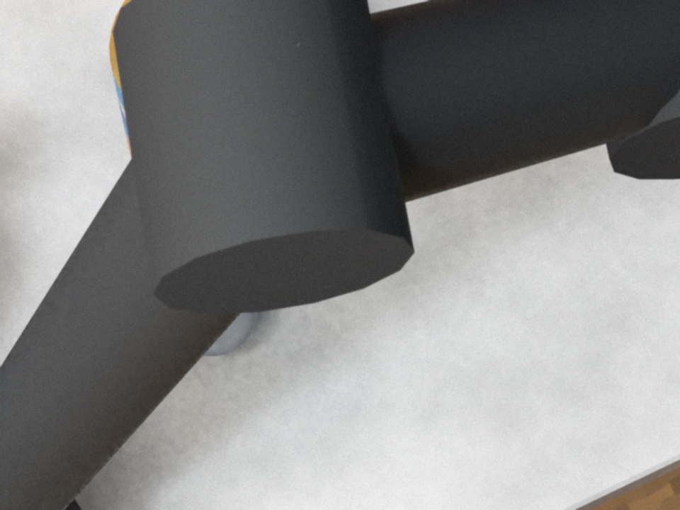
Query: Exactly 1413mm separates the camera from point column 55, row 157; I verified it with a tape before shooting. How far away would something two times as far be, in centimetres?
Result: 282.6 cm
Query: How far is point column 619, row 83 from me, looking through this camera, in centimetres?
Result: about 78.3 cm
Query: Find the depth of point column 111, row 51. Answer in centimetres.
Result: about 127.8 cm
